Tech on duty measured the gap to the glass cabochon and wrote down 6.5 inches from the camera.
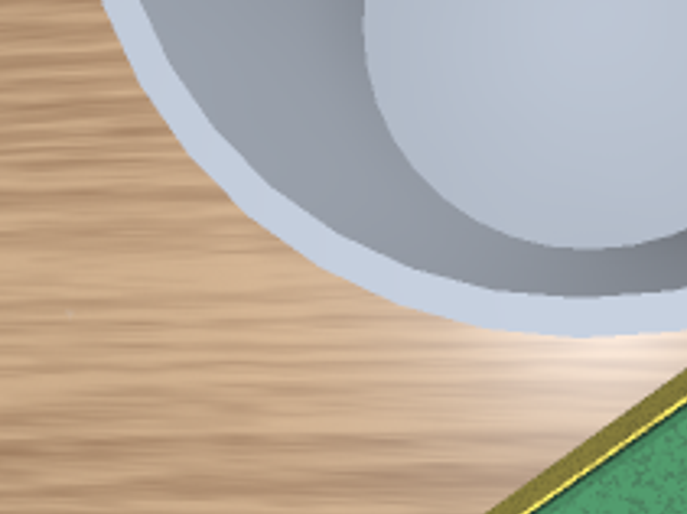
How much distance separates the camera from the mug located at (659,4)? 6.7 inches
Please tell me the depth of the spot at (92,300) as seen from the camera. 7.9 inches
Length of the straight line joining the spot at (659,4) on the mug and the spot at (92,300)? 4.4 inches
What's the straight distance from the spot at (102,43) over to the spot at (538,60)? 3.1 inches
